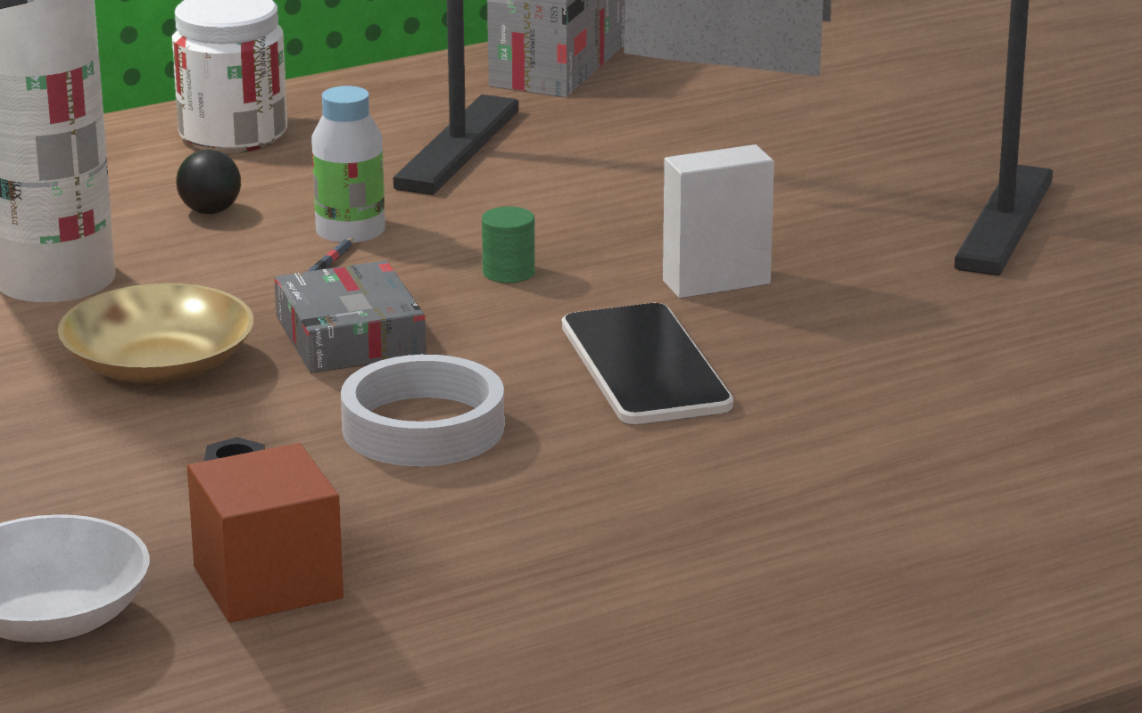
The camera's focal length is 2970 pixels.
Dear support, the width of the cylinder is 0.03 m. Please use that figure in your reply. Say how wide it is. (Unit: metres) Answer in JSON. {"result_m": 0.03}
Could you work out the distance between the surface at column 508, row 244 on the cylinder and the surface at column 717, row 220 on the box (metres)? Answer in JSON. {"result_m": 0.12}
